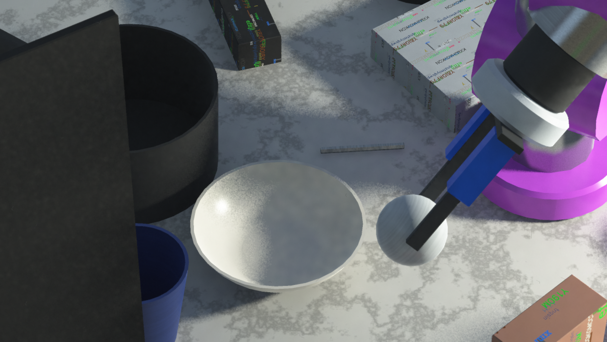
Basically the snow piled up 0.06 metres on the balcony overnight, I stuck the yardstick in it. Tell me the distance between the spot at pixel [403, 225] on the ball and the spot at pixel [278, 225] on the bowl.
0.32 metres

